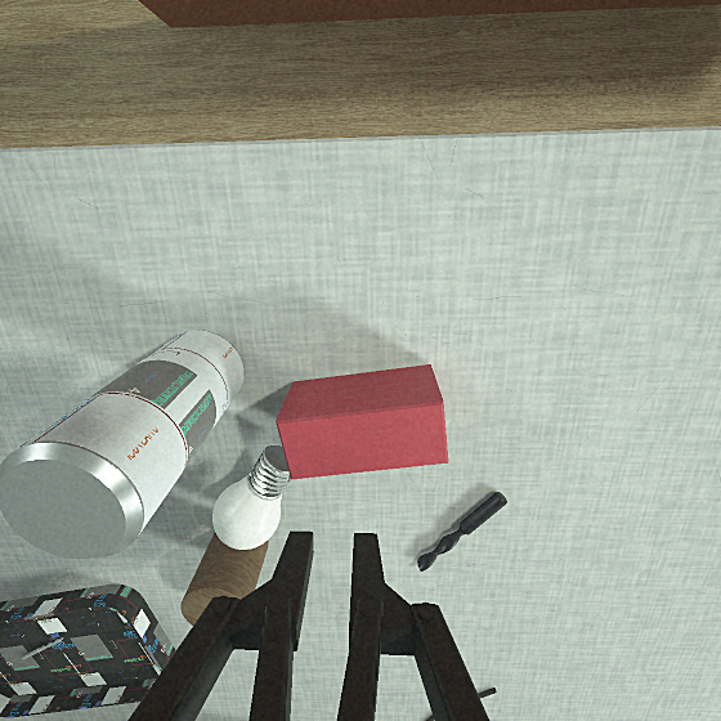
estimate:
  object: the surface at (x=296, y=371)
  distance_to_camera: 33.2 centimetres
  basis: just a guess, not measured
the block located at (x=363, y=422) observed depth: 21.9 centimetres
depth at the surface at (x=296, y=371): 26.8 centimetres
